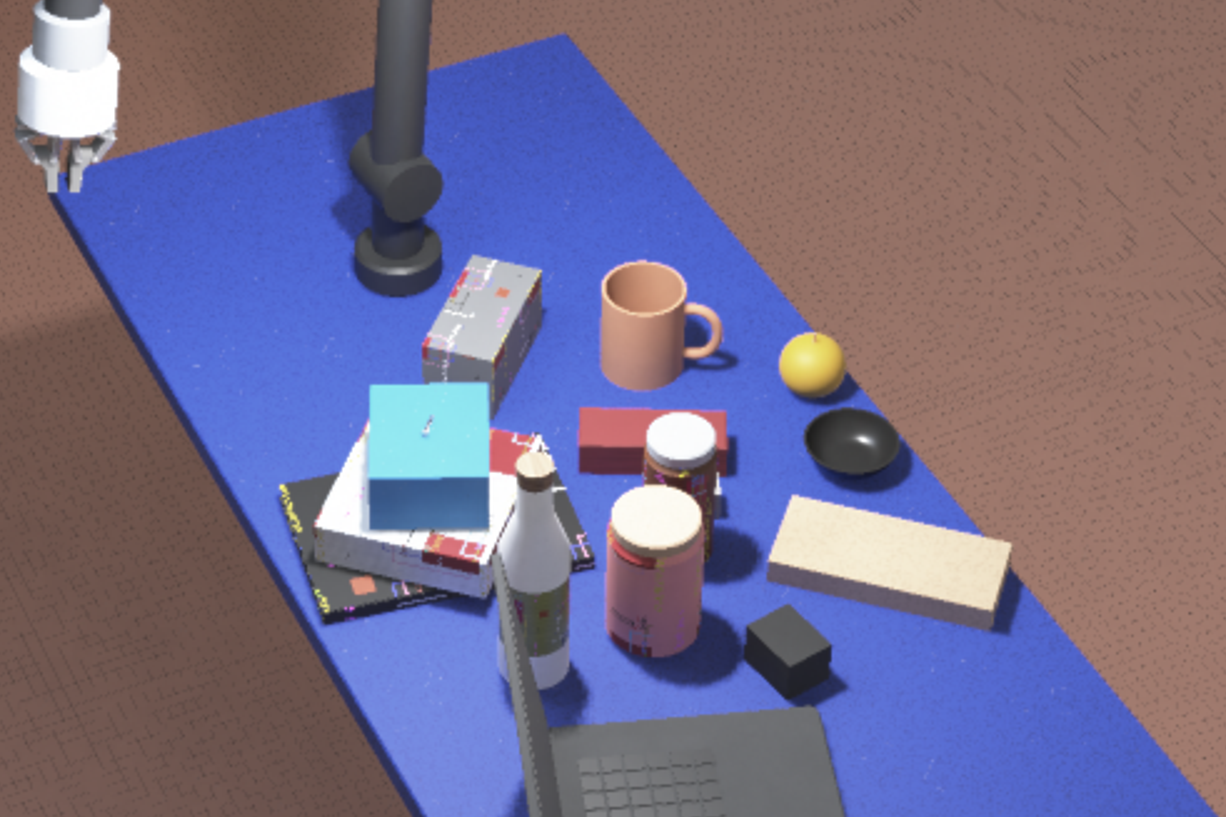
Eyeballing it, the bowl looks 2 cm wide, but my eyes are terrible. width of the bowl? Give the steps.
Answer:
Depth: about 295.5 cm
Edges: (805, 443), (897, 443)
Apparent size = 897 - 805 = 92 px
Focal length: about 3260 px
True size = depth * apparent size / focal length = 295.5 * 92 / 3260 = 8.3 cm
